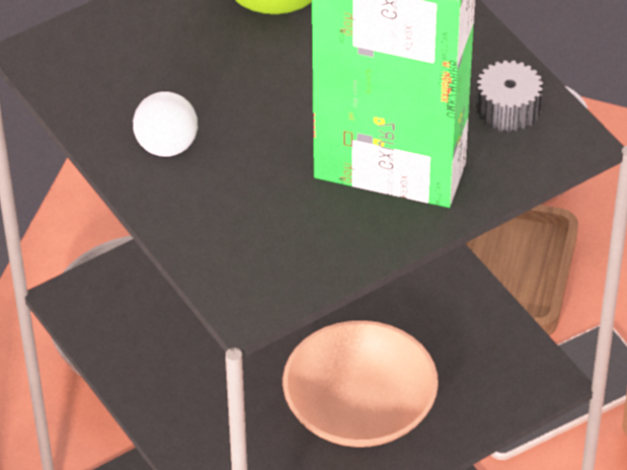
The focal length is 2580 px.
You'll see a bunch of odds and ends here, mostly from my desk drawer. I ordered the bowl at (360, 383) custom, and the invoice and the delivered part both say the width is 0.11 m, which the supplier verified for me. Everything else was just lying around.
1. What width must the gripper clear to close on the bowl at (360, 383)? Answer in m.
0.11 m
